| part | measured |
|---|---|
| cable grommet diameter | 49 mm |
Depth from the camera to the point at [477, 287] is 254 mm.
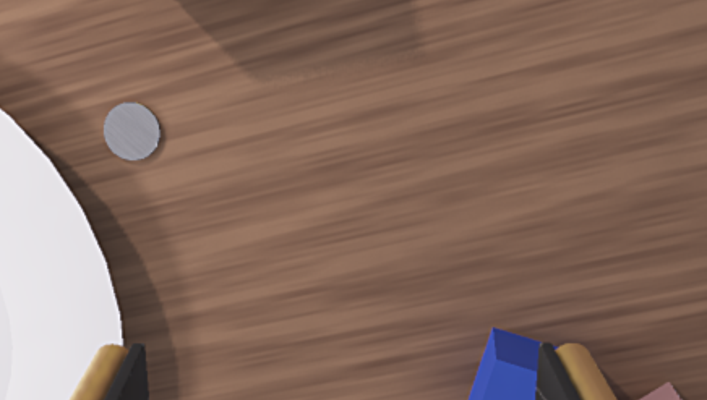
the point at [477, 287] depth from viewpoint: 254 mm
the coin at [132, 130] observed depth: 257 mm
